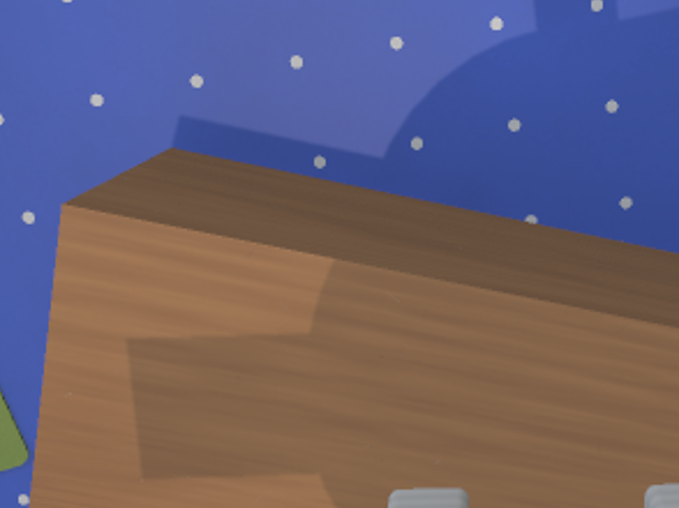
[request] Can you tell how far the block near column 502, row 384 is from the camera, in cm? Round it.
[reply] about 16 centimeters
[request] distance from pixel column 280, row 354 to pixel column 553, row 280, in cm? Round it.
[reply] about 5 centimeters
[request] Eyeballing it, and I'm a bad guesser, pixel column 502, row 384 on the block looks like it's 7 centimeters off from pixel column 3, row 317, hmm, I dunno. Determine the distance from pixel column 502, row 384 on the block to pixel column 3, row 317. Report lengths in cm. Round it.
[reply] about 12 centimeters
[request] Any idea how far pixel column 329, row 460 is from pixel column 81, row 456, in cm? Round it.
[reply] about 4 centimeters
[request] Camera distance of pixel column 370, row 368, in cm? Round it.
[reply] about 16 centimeters
